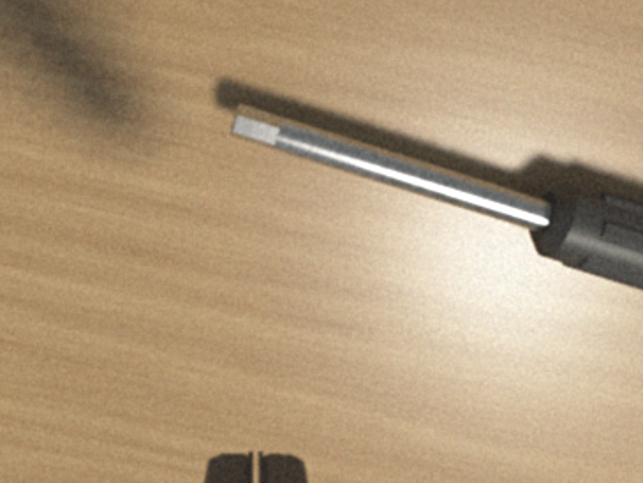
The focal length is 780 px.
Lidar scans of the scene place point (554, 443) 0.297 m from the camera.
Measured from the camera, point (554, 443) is 0.297 m away.
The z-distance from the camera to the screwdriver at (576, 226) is 0.238 m.
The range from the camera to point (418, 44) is 0.238 m.
